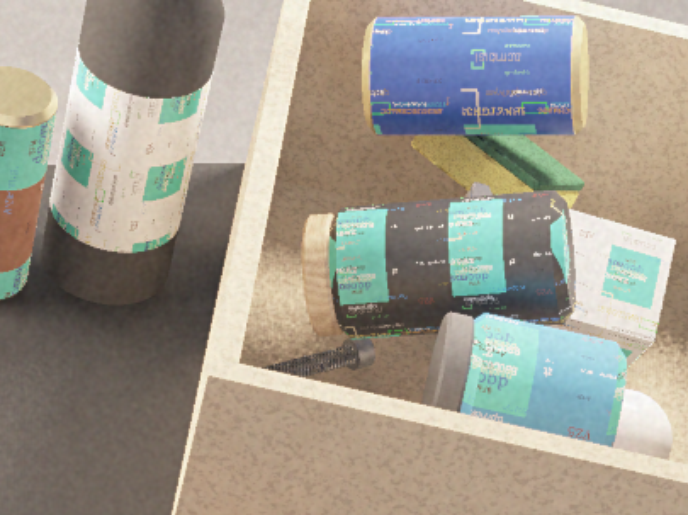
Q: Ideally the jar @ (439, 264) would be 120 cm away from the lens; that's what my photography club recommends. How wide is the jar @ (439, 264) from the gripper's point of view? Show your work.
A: Depth: about 161.8 cm
Edge pixels: (433, 201), (442, 319)
Span in pixels = sqrt((442 - 433)^2 + (319 - 201)^2) = 118 px
Focal length: about 2970 px
True span = depth * span in pixels / focal length = 161.8 * 118 / 2970 = 6.4 cm
